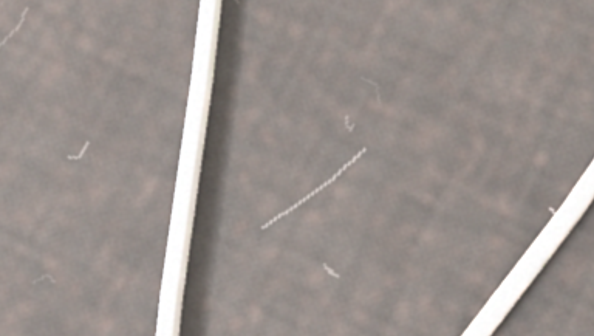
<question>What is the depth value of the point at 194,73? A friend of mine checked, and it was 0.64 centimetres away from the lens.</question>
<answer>It looks closer to 33.1 centimetres, so I'd double-check that 0.64 centimetres.</answer>
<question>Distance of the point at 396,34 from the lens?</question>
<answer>The camera is 33.9 centimetres from the point at 396,34.</answer>
